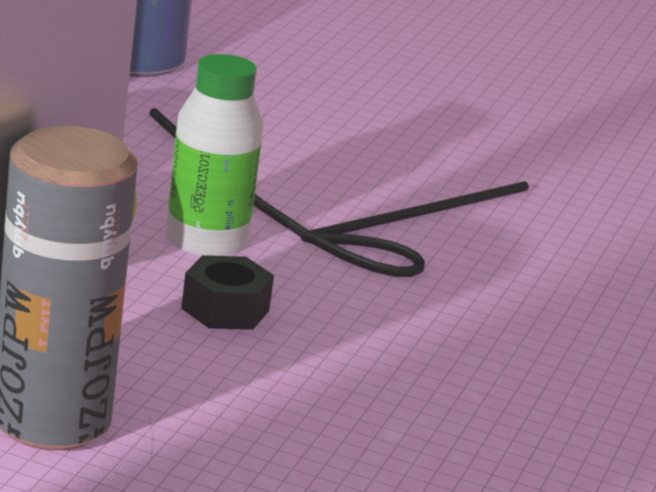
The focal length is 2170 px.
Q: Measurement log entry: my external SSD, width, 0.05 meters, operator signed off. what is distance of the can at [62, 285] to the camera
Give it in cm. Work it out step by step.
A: Real span ≈ 5.2 cm
Edge pixels: (1, 283), (124, 292)
Span in the image = √((124 - 1)² + (292 - 283)²) = 123 px
Distance = focal length · real span / span in the image = 2170 · 5.2 / 123 = 91.7 cm
